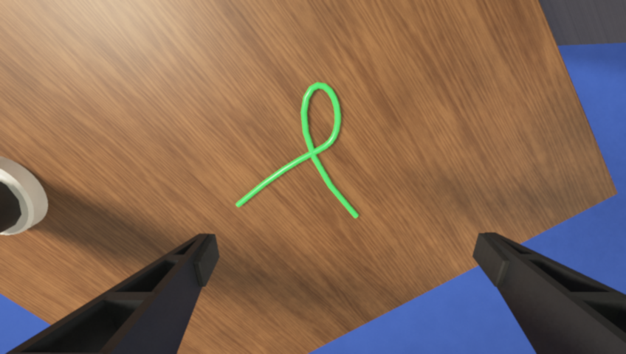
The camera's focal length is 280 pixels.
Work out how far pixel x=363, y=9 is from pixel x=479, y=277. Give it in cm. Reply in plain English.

Around 126.8 centimetres, point to point.

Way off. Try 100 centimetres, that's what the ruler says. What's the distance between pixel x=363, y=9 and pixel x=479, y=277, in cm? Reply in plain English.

I get 100 centimetres.

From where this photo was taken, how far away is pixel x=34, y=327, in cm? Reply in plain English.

The depth is 104.3 centimetres.

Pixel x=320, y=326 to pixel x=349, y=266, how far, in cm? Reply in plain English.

Straight line: 8.8 centimetres.

